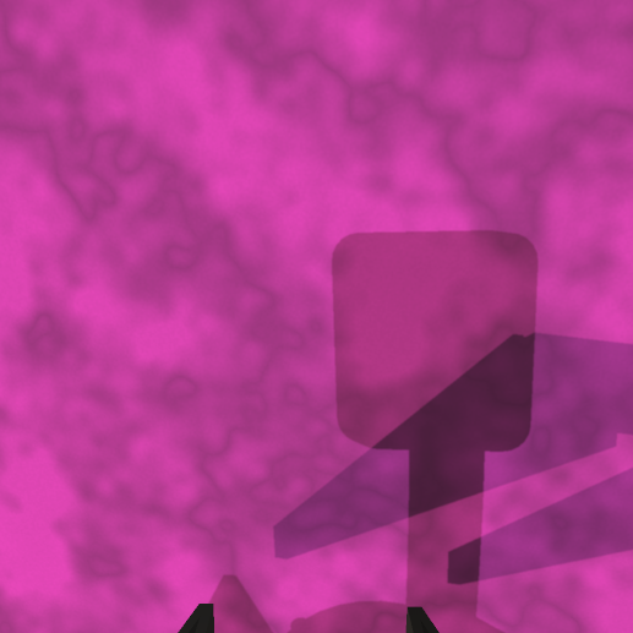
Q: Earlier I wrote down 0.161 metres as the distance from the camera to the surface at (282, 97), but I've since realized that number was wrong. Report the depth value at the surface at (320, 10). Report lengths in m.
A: 0.117 metres
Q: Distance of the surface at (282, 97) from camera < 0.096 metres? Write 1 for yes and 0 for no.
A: 0
